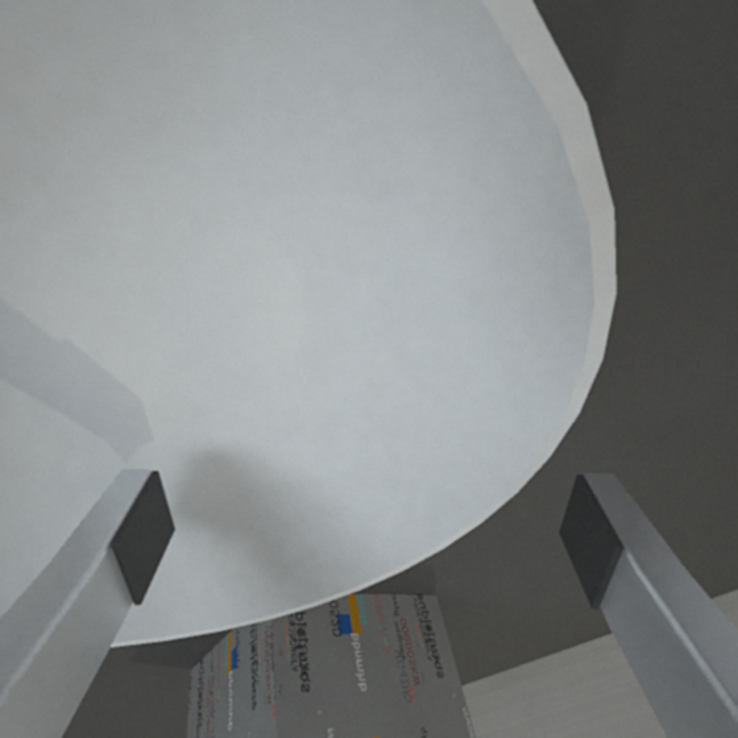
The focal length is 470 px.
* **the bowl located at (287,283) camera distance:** 10 cm
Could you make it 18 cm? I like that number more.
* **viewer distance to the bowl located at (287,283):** 10 cm
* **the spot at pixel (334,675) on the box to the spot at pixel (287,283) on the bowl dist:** 20 cm
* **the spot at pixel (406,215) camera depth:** 8 cm
